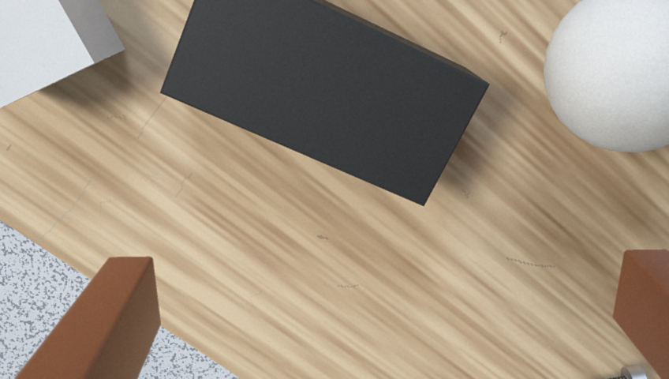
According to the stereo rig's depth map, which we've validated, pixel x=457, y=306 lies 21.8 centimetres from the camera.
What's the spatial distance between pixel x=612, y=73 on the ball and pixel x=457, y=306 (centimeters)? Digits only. 9.9
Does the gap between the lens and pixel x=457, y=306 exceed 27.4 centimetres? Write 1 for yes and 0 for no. 0
